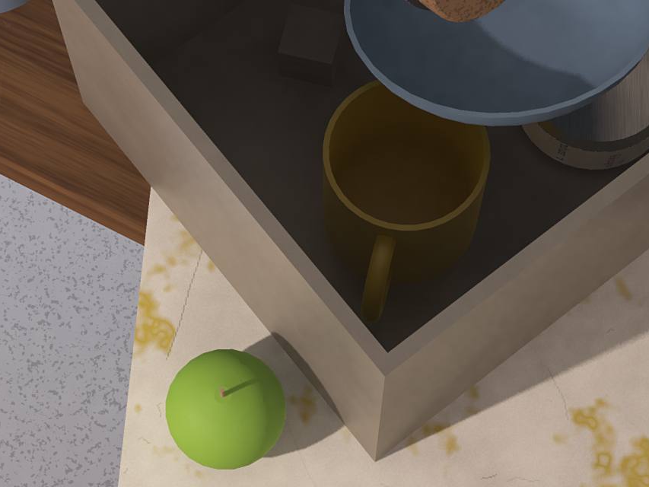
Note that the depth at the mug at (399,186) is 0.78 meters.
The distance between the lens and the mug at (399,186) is 0.78 meters.
